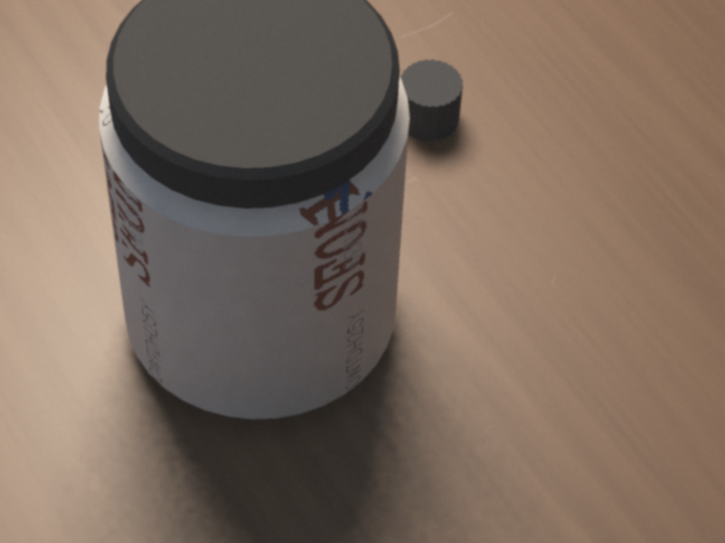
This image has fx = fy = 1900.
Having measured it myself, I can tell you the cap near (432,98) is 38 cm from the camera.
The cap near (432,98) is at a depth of 38 cm.
